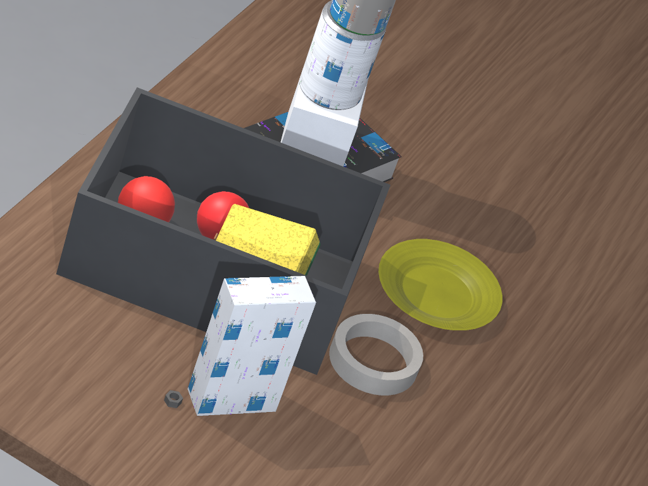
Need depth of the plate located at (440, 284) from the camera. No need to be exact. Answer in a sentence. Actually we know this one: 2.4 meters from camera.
The camera is separated from the plate located at (440, 284) by 2.4 meters.
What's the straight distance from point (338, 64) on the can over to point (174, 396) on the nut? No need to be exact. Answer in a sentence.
As the crow flies, point (338, 64) on the can to point (174, 396) on the nut is 0.4 meters.
